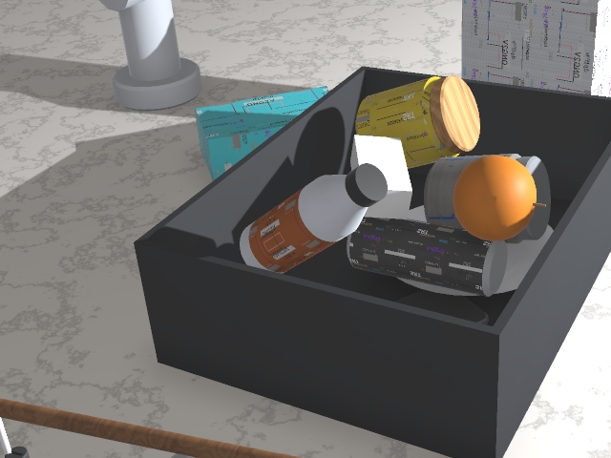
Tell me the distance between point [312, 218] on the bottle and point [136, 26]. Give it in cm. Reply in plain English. Just about 63.6 centimeters.
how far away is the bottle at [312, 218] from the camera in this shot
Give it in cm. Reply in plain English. The depth is 71.3 centimeters.
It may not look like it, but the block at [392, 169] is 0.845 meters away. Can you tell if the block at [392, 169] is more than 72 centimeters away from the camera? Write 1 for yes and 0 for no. 1
